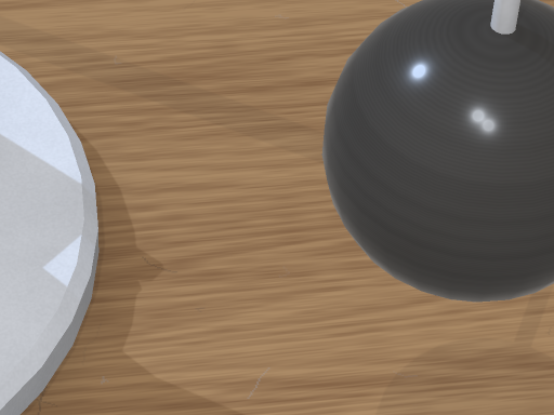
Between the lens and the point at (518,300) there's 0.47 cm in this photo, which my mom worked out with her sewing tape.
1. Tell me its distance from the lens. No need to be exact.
About 0.47 meters, going by the photo. Is 0.47 cm a typo?
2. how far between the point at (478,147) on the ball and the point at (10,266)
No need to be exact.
approximately 0.21 meters
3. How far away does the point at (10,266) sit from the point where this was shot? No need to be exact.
approximately 0.45 meters
